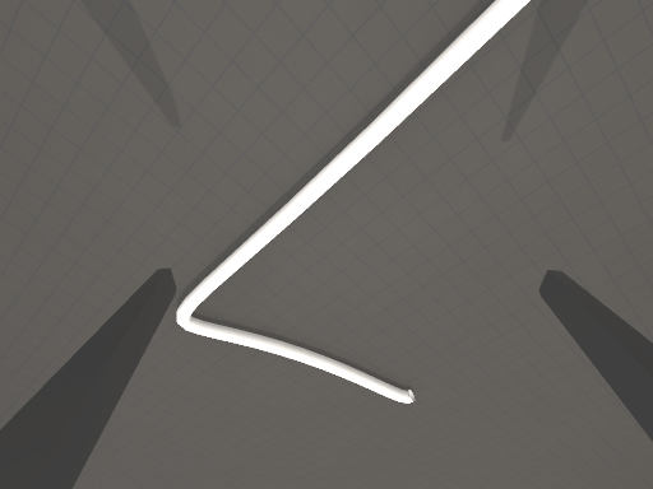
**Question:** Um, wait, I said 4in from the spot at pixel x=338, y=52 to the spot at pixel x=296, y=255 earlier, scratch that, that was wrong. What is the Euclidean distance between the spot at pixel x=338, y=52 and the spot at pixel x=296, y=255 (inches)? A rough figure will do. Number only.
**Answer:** 3

